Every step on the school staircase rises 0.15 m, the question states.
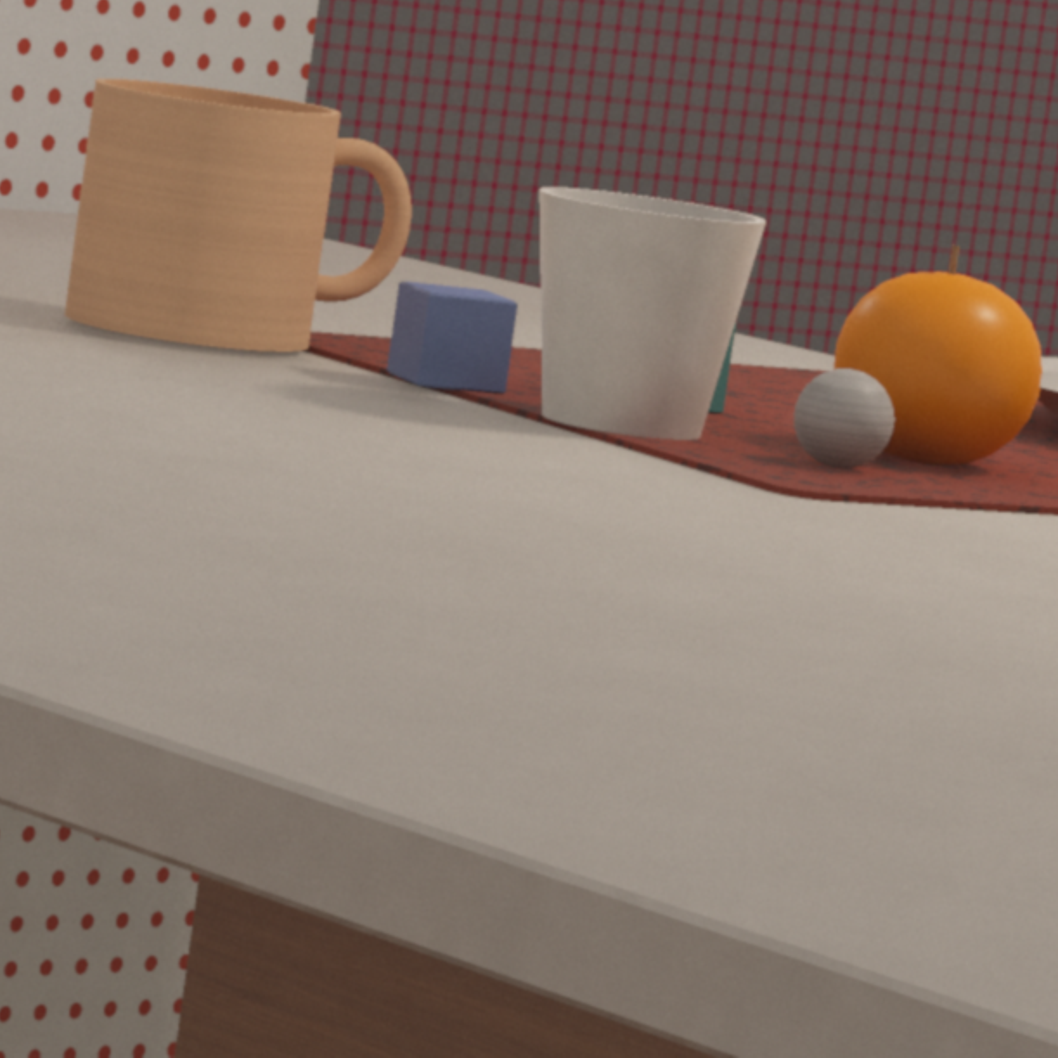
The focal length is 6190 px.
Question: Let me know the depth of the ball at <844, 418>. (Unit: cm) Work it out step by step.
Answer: True span ~ 3.3 cm
Endpoints: (793, 419), (892, 419)
Span in the image = 892 - 793 = 99 px
Distance = focal length * true span / span in the image = 6190 * 3.3 / 99 = 206.3 cm
